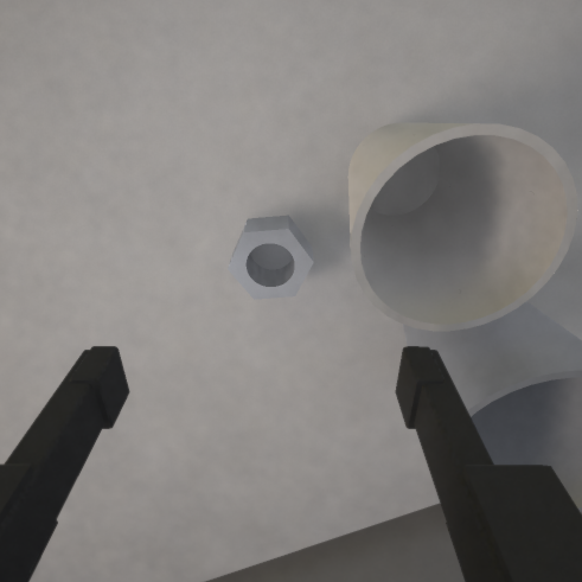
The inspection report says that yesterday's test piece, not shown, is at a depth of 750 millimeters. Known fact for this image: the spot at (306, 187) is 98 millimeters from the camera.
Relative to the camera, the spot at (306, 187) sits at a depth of 98 millimeters.
